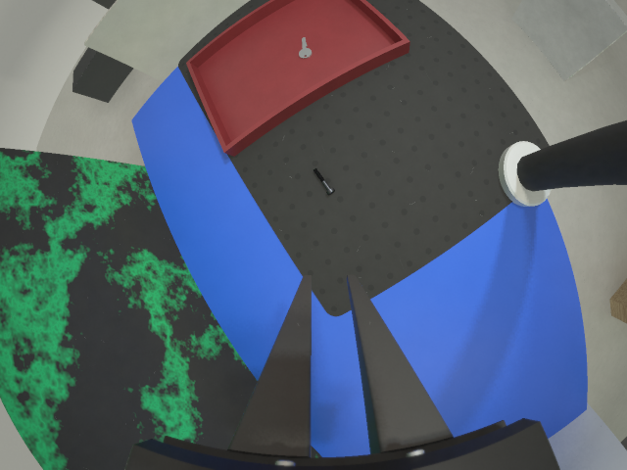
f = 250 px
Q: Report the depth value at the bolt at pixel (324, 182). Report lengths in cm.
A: 33 cm.
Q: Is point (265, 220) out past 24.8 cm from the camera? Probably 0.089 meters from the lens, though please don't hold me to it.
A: Yes.
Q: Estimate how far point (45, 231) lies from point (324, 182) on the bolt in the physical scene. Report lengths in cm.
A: 52.3 cm.
